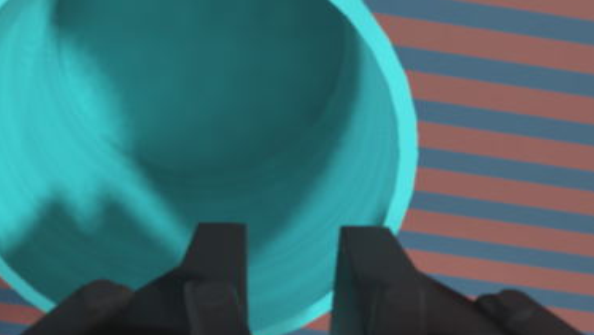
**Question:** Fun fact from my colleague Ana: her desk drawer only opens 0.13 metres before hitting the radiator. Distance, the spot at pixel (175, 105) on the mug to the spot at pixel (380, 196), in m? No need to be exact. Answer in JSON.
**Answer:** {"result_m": 0.08}

